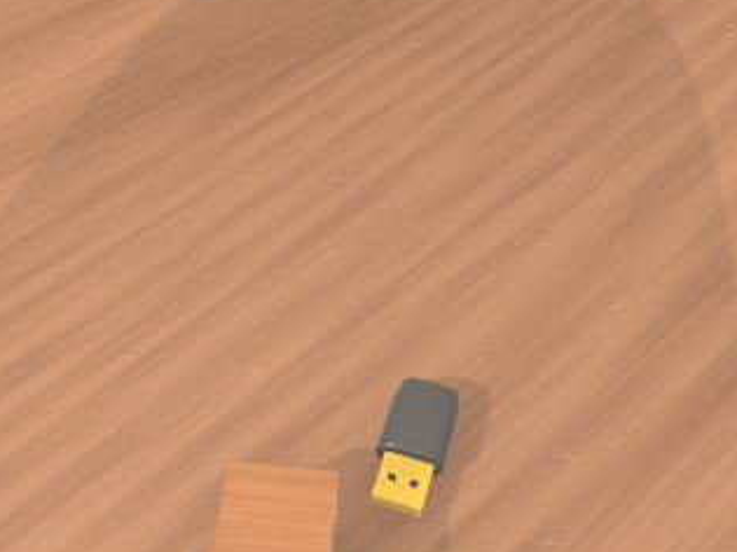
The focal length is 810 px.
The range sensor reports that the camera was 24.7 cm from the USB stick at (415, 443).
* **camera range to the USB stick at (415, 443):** 24.7 cm
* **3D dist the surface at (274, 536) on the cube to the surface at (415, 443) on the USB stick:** 5.7 cm
